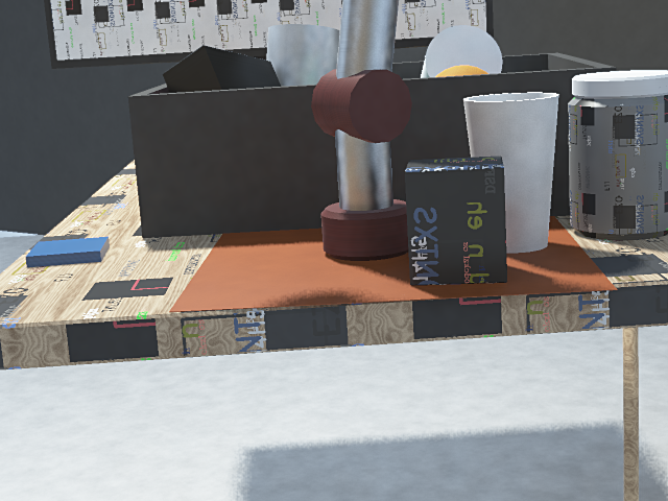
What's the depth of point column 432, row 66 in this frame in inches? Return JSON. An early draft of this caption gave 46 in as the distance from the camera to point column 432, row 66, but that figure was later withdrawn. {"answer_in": 41}
